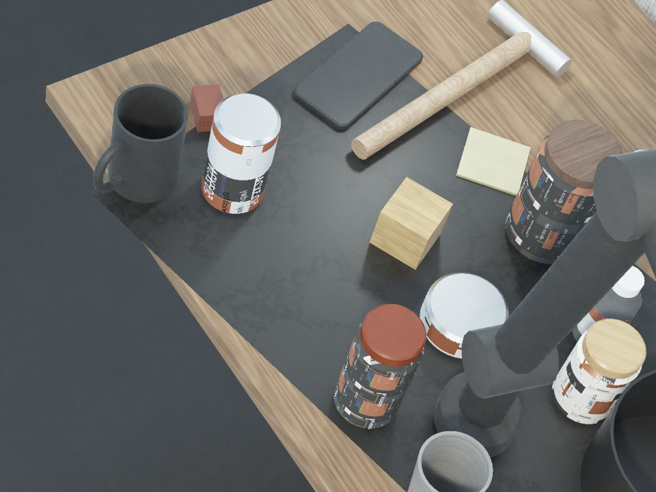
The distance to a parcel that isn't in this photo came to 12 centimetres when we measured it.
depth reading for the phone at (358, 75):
167.6 centimetres
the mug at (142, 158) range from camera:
147.8 centimetres
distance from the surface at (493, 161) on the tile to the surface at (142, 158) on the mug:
40.1 centimetres
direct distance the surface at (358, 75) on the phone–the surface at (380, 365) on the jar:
44.6 centimetres
